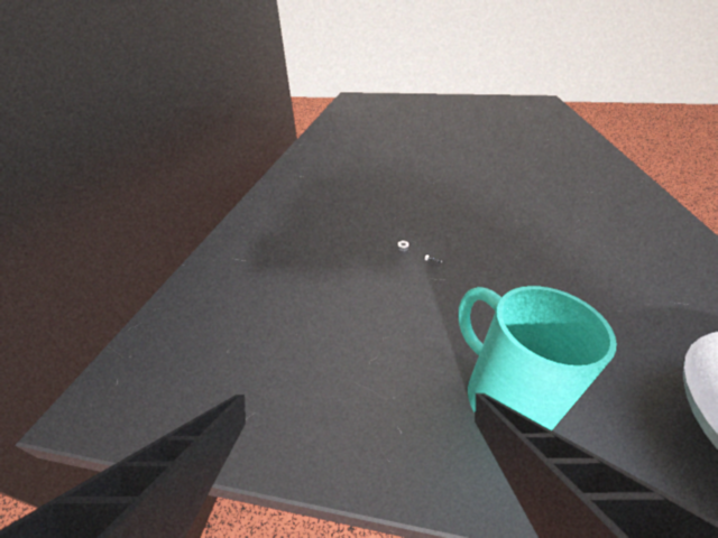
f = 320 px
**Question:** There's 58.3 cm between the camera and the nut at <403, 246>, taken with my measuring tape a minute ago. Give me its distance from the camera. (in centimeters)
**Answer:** Relative to the camera, the nut at <403, 246> sits at a depth of 58.3 cm.

